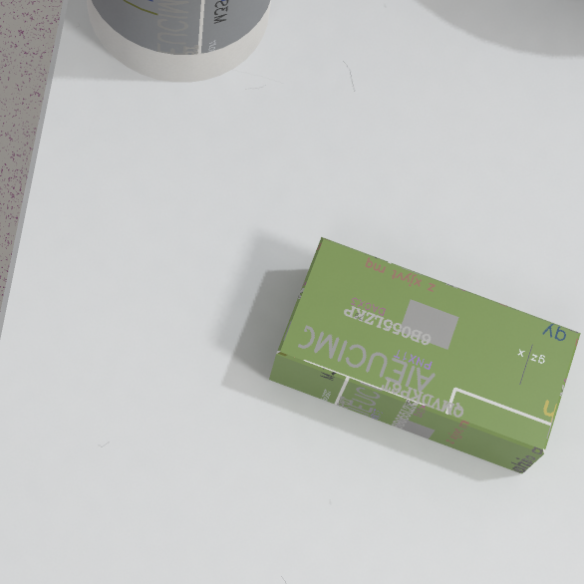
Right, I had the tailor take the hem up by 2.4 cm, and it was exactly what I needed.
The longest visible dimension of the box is 7.9 cm.
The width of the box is 4.3 cm.
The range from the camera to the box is 34.9 cm.
